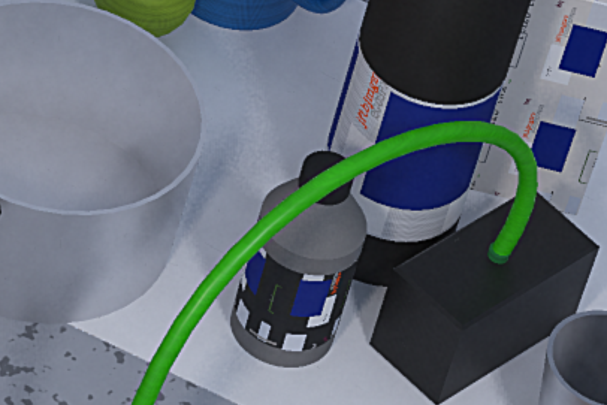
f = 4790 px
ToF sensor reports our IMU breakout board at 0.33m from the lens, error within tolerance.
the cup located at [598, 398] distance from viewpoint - 2.76m.
